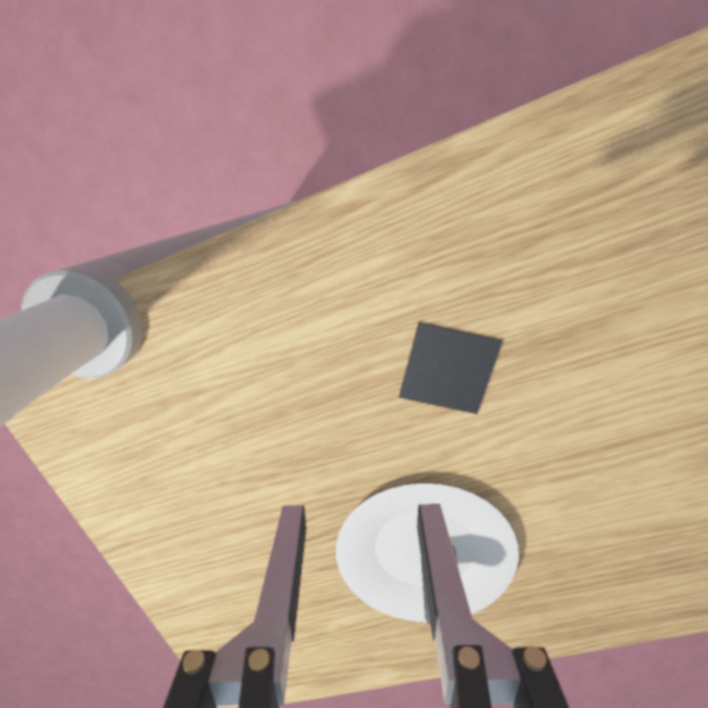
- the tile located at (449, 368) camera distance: 36.3 cm.
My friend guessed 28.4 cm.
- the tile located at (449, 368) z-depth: 36.3 cm.
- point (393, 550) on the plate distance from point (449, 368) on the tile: 19.6 cm.
